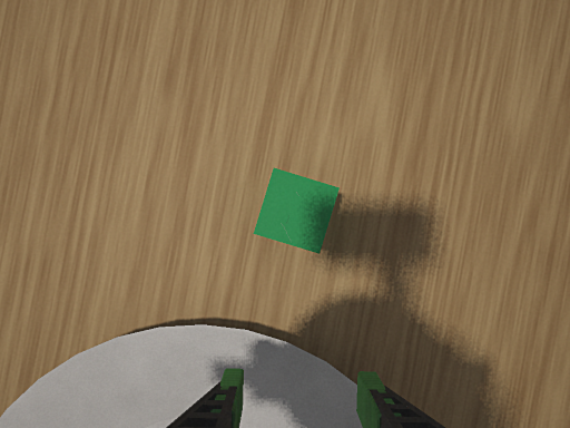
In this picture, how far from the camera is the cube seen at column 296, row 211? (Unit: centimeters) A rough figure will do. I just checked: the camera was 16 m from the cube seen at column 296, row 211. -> About 16 cm, going by the photo. Is 16 m a typo?
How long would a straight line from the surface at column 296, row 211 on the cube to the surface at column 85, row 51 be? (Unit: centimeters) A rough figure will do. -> ~15 cm
